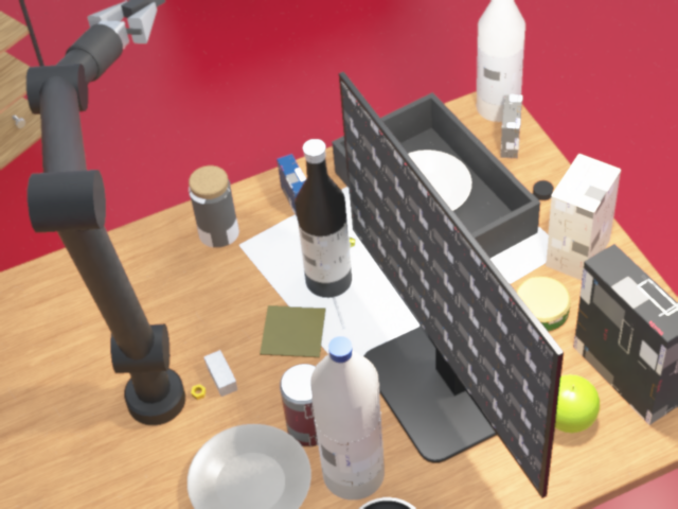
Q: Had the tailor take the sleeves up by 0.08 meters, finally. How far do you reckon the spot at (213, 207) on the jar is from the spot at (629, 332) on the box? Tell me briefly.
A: Around 0.67 meters.
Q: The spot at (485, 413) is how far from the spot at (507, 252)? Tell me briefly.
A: Straight line: 0.39 meters.
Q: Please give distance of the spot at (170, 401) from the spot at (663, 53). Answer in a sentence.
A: I get 1.94 meters.
